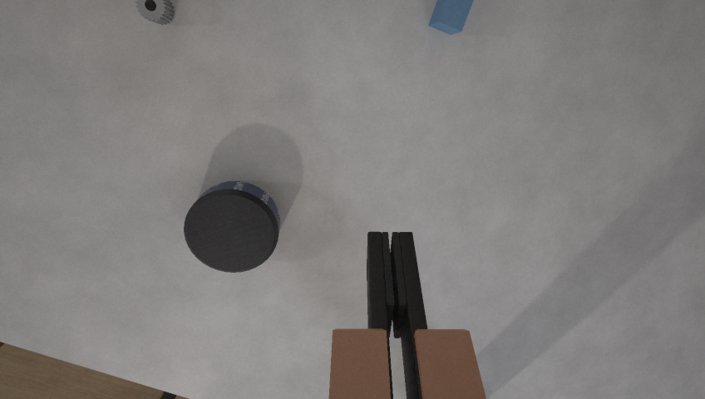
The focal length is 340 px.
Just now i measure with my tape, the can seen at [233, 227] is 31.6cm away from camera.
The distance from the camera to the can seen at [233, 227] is 31.6cm.
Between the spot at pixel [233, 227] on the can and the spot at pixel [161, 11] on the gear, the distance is 18.2cm.
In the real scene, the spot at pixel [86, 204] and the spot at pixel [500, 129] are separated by 41.3cm, point to point.
